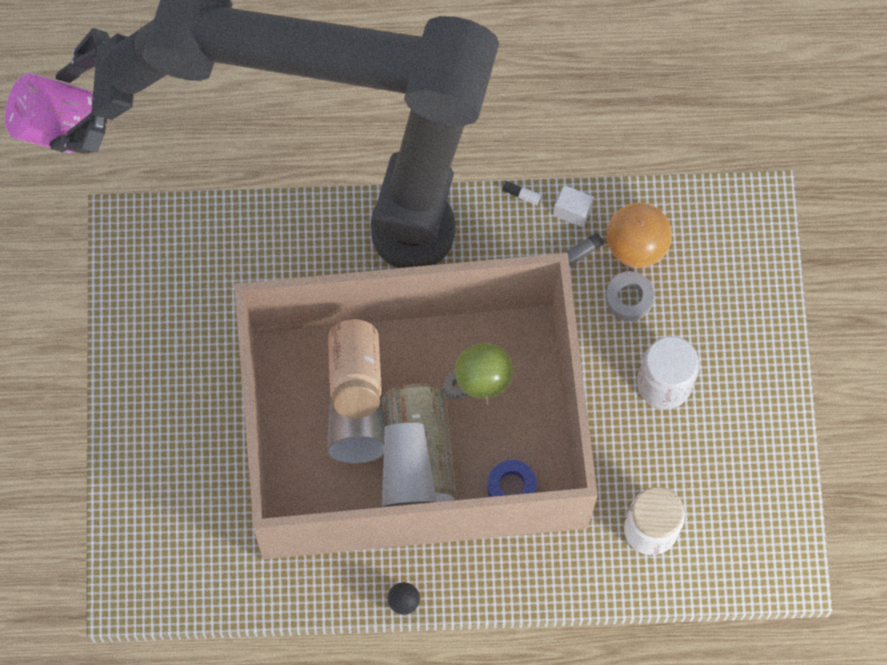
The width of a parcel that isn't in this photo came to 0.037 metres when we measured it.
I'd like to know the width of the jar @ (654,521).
0.06 metres
